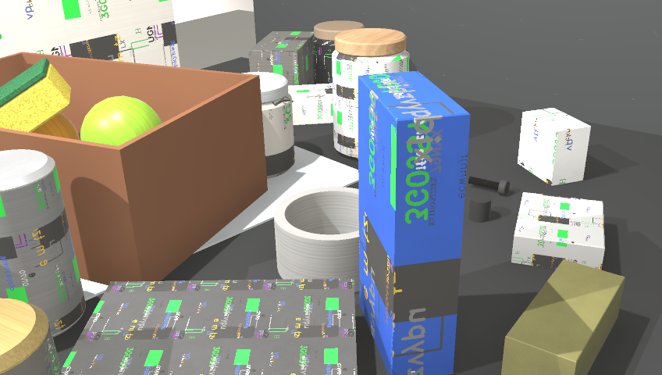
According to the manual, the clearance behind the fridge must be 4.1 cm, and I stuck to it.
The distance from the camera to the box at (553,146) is 66.1 cm.
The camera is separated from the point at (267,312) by 43.7 cm.
